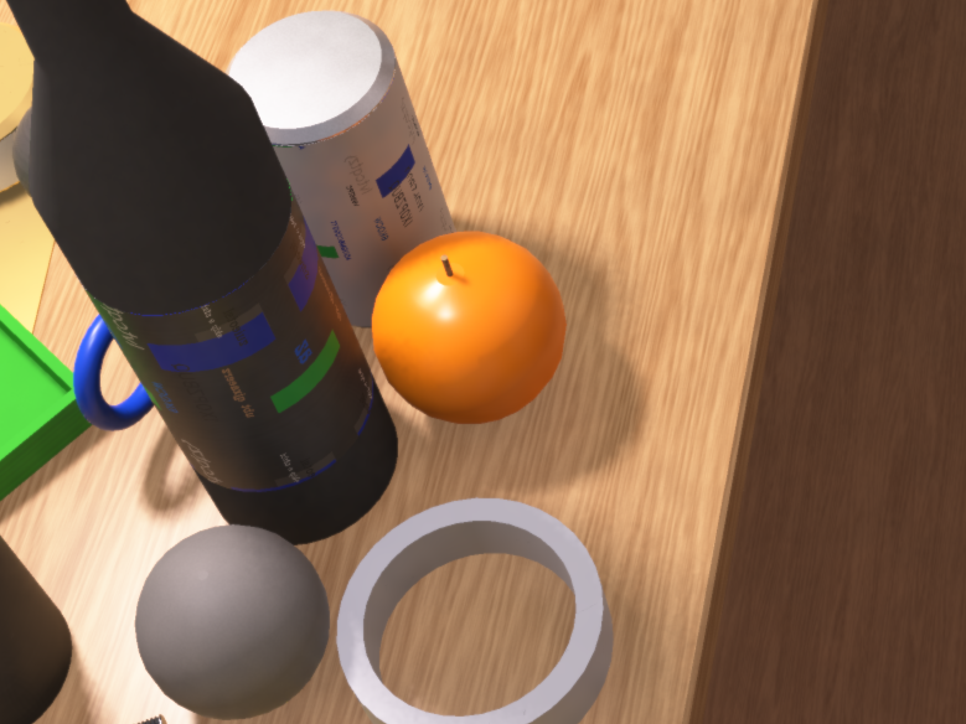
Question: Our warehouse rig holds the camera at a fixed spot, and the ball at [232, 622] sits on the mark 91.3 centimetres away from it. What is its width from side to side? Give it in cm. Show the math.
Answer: Depth = 91.3 cm (as stated)
Edges: (162, 692), (302, 552)
Apparent size = √((302 − 162)² + (692 − 552)²) = 198 px
Focal length ≈ 2010 px
True size = depth × apparent size / focal length = 91.3 × 198 / 2010 = 9.0 cm
